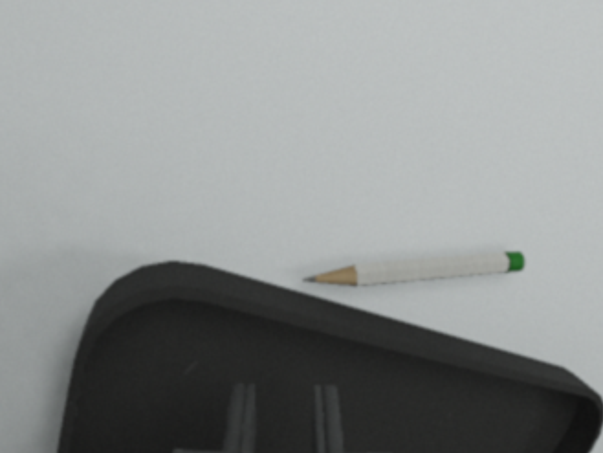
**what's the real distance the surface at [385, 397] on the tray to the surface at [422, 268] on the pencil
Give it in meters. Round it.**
0.05 m

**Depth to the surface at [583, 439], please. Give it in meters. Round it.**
0.21 m

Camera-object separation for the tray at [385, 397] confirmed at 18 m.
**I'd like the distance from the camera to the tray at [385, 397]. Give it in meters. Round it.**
That 18 m doesn't fit this picture. I'd estimate 0.18 m.

